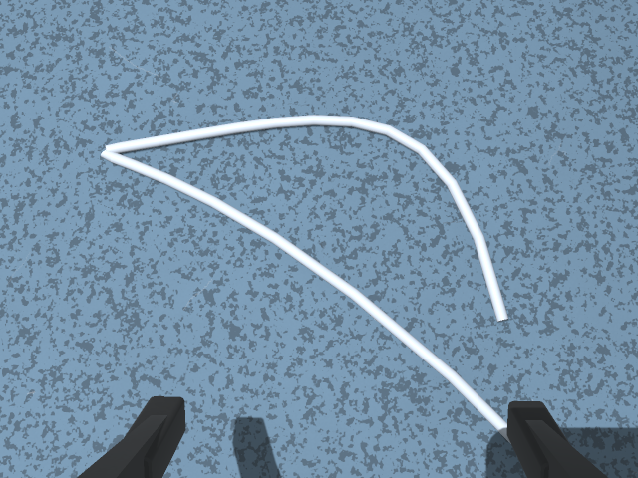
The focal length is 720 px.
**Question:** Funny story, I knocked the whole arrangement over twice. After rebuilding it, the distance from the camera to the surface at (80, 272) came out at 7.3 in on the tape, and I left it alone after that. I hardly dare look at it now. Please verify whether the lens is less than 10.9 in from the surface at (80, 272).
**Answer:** yes

